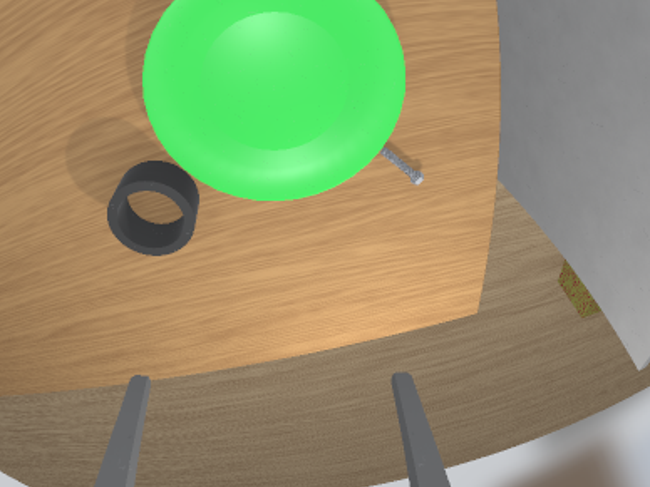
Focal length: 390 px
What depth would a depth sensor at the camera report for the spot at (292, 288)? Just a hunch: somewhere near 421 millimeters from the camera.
It's 548 millimeters away.

